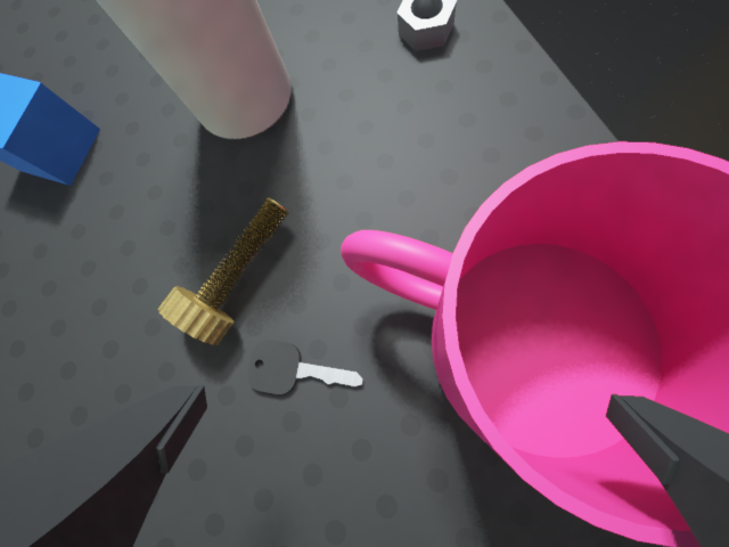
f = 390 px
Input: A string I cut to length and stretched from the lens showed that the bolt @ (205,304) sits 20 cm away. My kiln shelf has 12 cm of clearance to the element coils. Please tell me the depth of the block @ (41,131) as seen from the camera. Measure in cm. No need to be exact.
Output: Around 23 cm.
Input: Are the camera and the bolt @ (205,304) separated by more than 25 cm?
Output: No.
